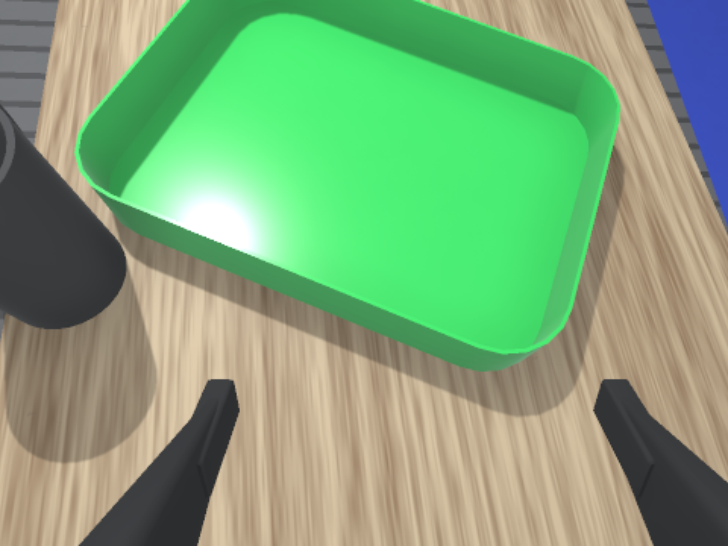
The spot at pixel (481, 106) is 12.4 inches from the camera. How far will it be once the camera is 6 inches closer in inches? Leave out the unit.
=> 6.4
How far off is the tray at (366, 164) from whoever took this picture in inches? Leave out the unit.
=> 11.5
